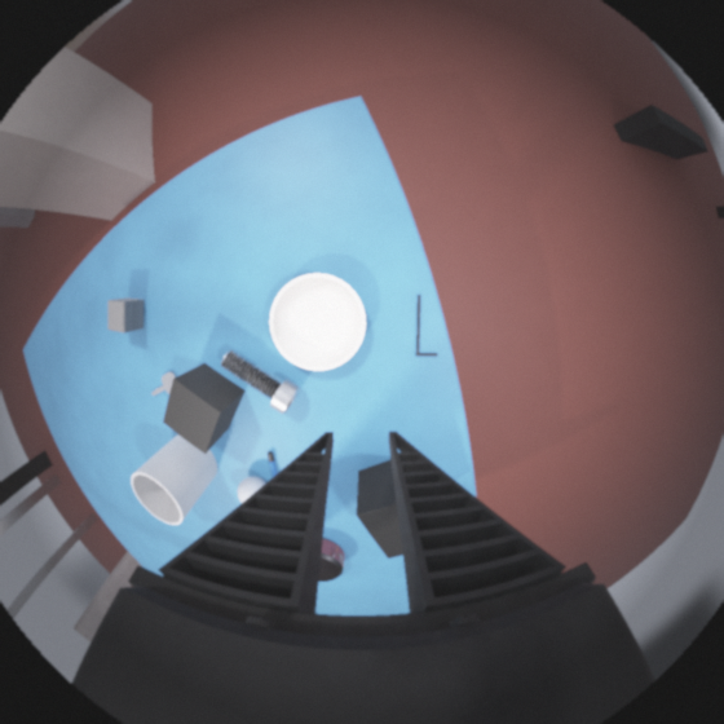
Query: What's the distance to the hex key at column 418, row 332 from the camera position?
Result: It's 0.24m away.
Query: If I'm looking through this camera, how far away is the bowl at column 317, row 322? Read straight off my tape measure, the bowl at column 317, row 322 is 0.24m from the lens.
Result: That's 0.24m.
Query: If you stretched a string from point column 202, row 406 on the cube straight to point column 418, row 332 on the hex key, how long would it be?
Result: It comes to 0.206m.
